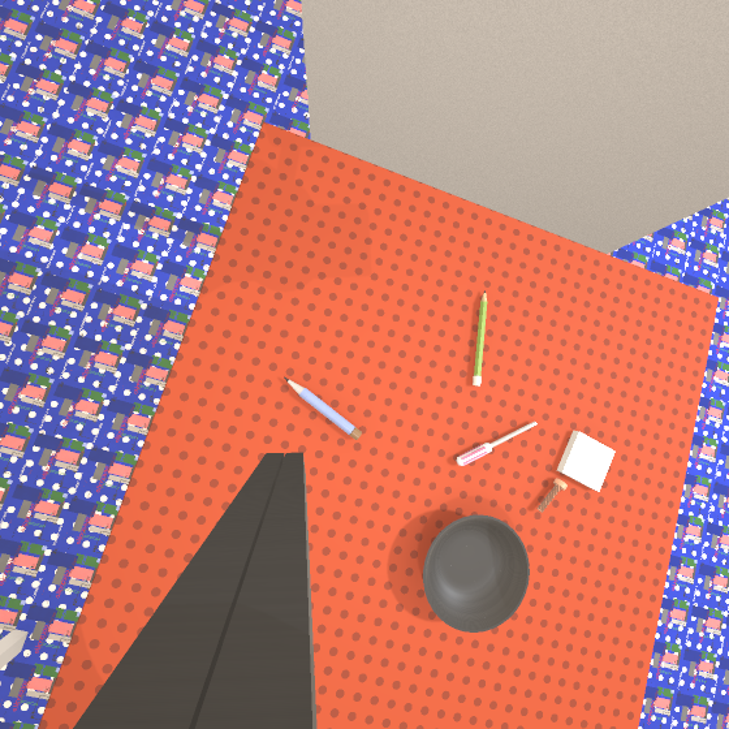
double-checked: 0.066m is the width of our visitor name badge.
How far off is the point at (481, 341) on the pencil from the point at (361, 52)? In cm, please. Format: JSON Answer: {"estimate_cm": 48.2}
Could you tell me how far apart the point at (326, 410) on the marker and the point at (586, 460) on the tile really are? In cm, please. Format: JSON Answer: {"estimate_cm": 36.4}
